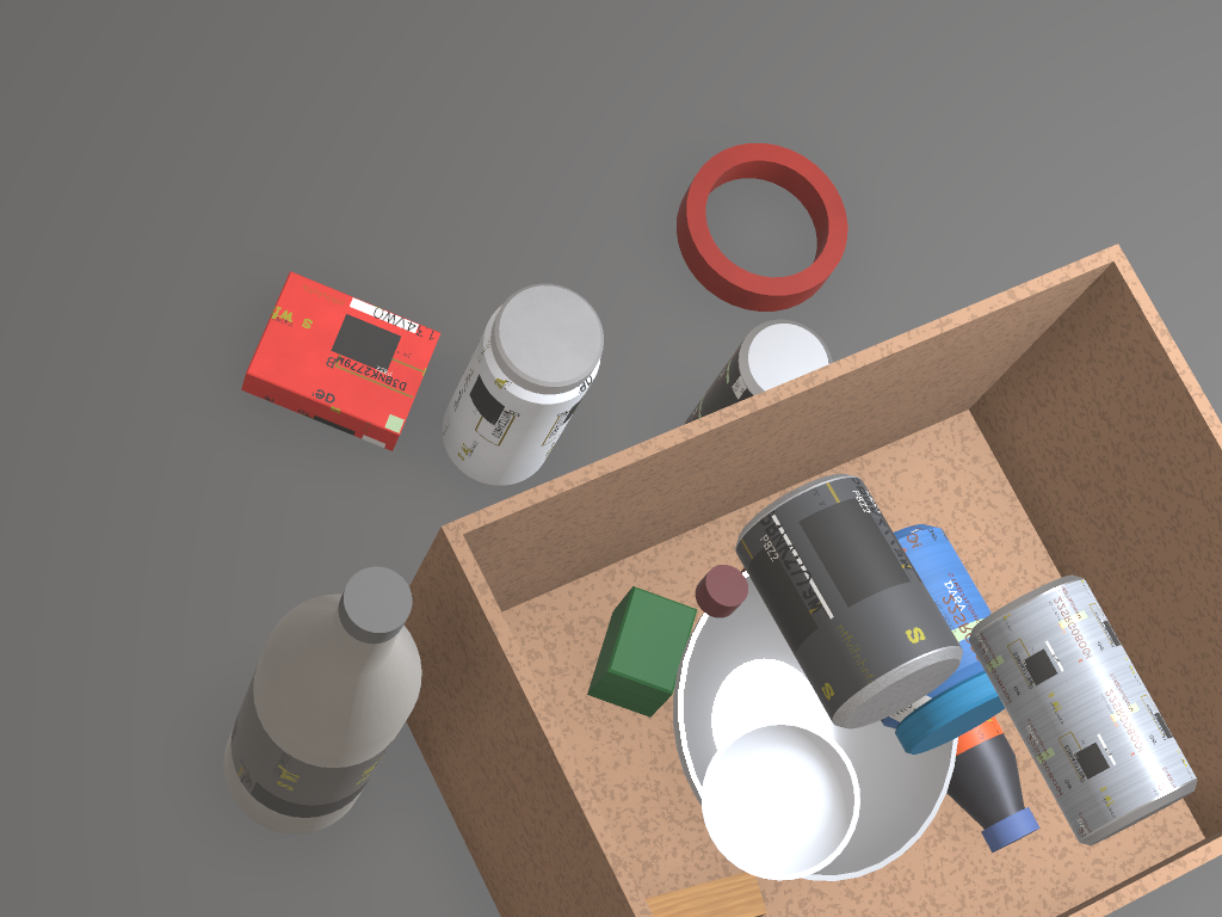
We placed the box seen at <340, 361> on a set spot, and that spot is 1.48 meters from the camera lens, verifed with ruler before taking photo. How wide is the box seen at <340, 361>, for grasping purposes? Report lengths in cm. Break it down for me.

Distance = 148.0 cm (as stated)
Endpoints: (265, 330), (416, 392)
Size in pixels = sqrt((416 - 265)^2 + (392 - 330)^2) = 163 px
Focal length: about 2670 px
Actual size = distance * size in pixels / focal length = 148.0 * 163 / 2670 = 9.0 cm
